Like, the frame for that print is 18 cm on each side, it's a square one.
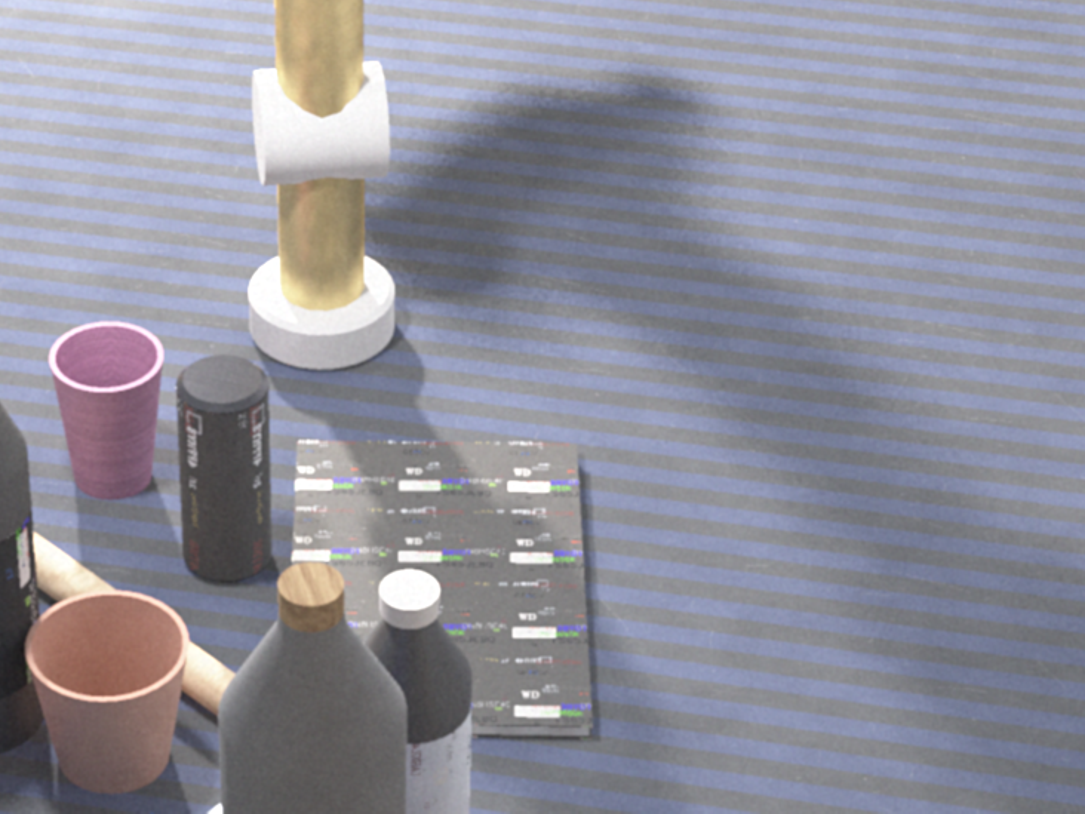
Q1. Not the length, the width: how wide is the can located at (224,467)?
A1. 5 cm

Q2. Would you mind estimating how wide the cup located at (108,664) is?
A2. 8 cm

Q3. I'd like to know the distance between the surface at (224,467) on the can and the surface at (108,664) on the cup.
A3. 14 cm

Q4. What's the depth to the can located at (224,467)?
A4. 201 cm

